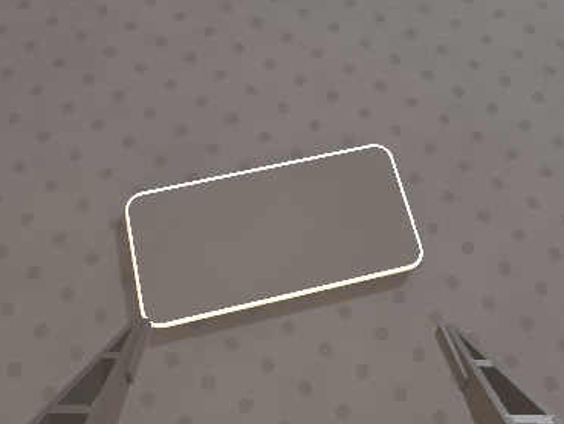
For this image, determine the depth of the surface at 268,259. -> 197 mm from the camera.
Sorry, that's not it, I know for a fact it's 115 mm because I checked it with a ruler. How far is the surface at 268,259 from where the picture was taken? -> Depth: 115 mm.
